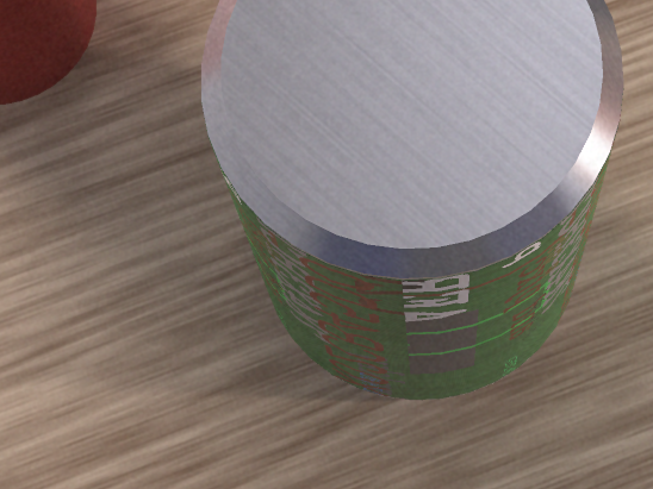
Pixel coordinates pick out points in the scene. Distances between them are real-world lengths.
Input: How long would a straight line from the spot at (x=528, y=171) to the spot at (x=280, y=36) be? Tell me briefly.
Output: Around 0.049 m.
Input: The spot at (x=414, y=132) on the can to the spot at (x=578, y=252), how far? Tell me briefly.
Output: It comes to 0.062 m.
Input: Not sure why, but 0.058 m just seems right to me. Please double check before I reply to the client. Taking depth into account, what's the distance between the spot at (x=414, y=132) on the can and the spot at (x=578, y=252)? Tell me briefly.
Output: They're about 0.062 m apart.
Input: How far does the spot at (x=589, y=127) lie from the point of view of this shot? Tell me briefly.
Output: It's roughly 0.284 m from the lens.
